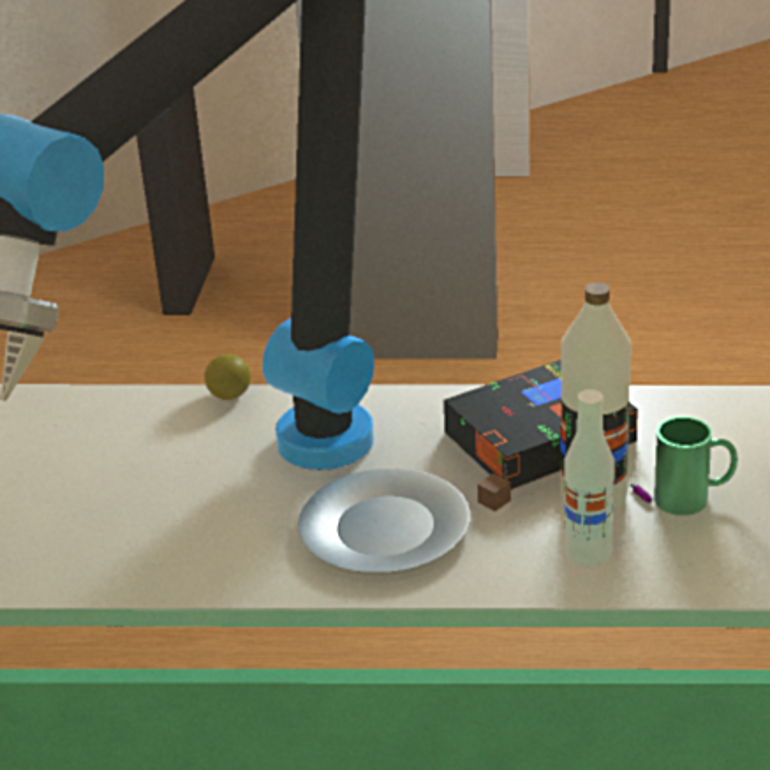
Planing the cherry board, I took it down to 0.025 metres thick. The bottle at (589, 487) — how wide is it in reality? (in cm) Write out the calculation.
Depth ≈ 185.2 cm
Edges: (564, 477), (612, 477)
Size in the image = 612 - 564 = 48 px
Focal length ≈ 1540 px
Actual size = depth · size in the image / focal length = 185.2 · 48 / 1540 = 5.8 cm
